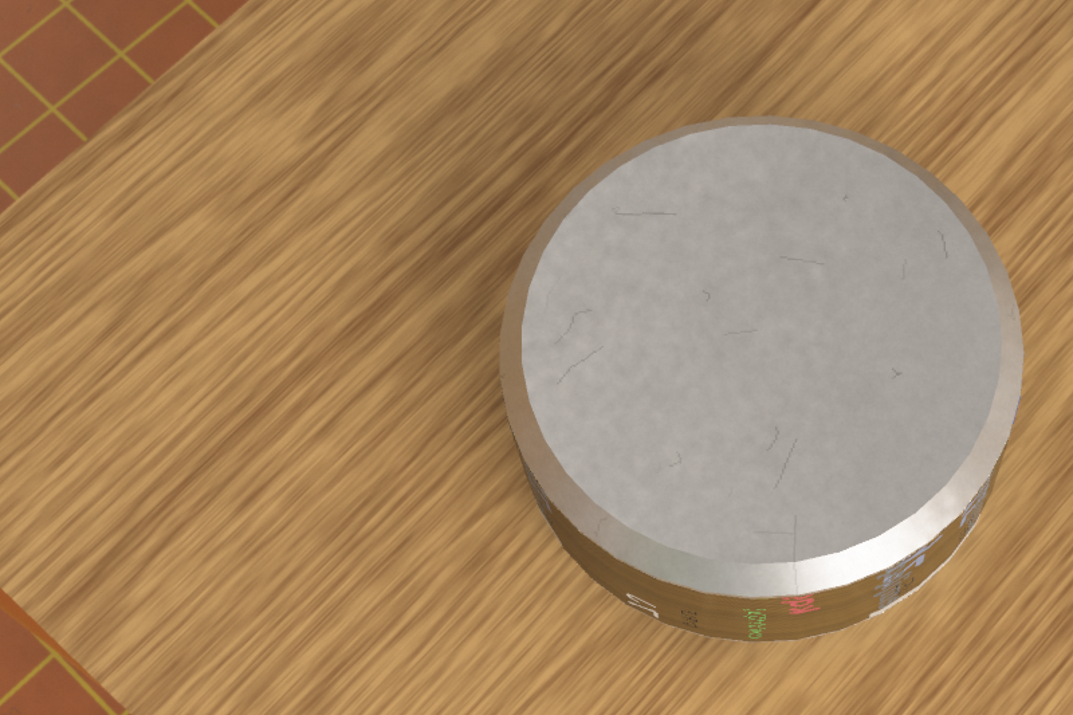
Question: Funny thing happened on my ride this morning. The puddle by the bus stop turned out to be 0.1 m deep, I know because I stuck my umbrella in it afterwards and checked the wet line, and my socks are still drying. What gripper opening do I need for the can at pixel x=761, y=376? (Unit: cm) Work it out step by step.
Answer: Depth ~ 31.5 cm
Edge pixels: (500, 378), (1021, 378)
Size in the image = 1021 - 500 = 521 px
Focal length ~ 1970 px
Actual size = depth * size in the image / focal length = 31.5 * 521 / 1970 = 8.3 cm
